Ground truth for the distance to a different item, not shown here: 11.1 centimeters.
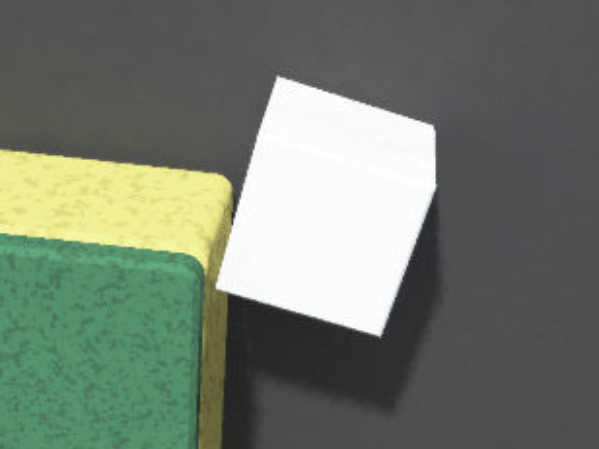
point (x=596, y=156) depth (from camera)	20.4 centimeters
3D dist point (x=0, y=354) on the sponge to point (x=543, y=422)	10.6 centimeters
